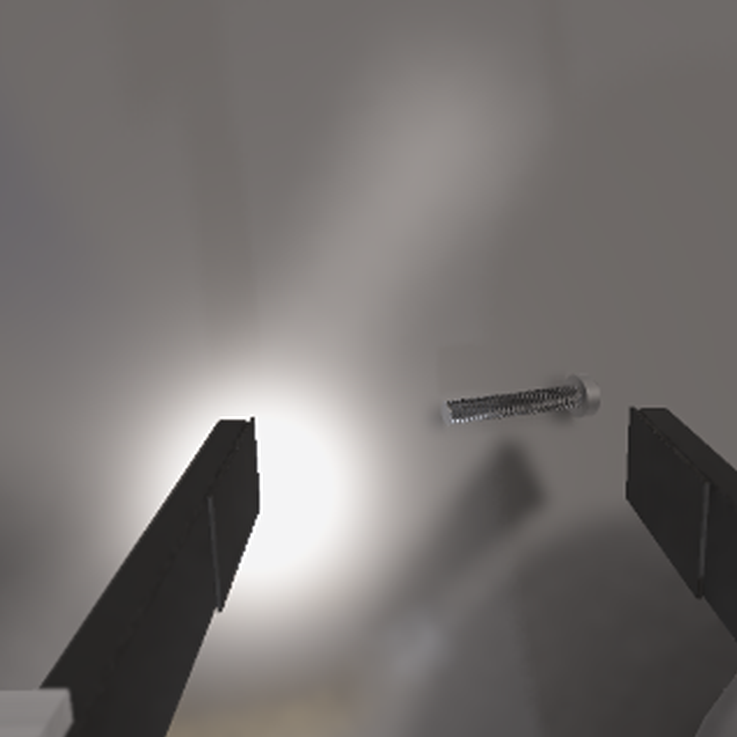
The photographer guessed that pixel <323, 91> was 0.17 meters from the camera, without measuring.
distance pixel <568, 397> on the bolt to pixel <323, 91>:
0.11 meters.
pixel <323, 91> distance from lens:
0.18 meters.
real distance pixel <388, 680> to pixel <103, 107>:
0.16 meters.
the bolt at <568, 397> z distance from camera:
0.17 meters.
